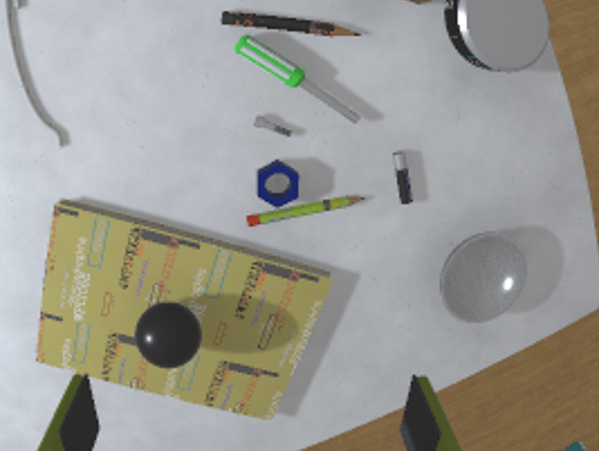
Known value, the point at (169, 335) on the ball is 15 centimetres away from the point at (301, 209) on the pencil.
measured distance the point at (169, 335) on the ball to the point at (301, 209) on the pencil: 15 centimetres
